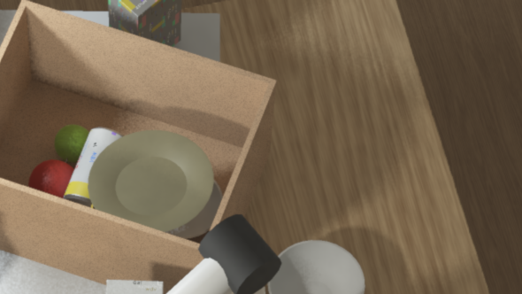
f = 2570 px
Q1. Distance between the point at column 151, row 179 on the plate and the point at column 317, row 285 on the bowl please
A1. 30 cm

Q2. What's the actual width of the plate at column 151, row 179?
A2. 18 cm

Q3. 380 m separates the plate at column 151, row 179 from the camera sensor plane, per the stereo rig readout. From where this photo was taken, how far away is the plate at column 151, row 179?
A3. It looks closer to 380 cm, so I'd double-check that 380 m.

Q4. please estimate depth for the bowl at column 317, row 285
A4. 386 cm

